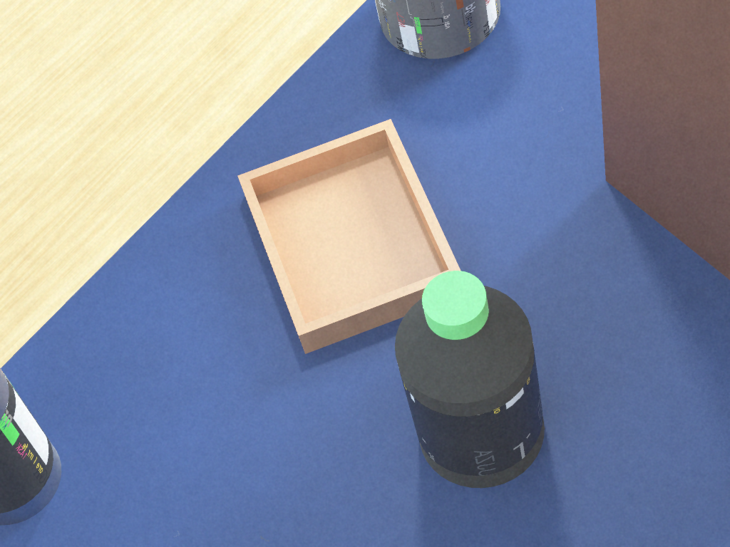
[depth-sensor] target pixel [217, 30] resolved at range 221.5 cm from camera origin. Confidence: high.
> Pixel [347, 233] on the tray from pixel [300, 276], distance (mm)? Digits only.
38
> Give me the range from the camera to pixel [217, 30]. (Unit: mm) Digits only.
2215
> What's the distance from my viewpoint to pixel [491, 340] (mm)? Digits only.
795
